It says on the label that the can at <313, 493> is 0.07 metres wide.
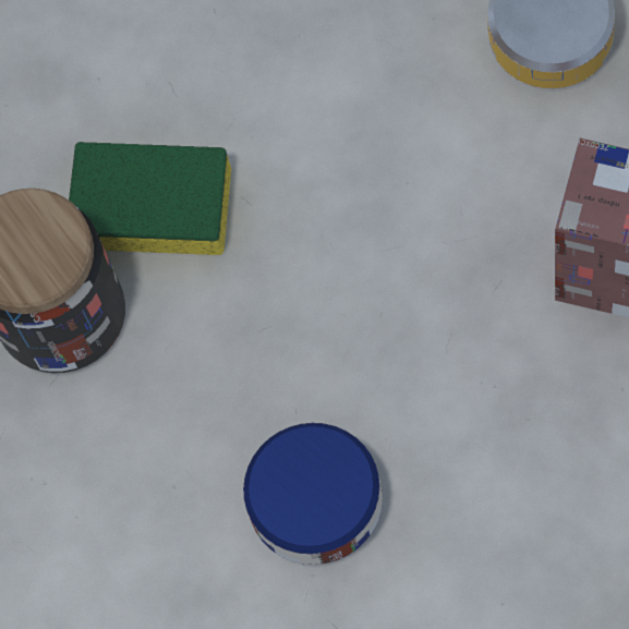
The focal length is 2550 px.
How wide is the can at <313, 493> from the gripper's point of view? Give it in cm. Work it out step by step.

Physical span = 7.0 cm (your figure)
So the width is 7.0 cm.
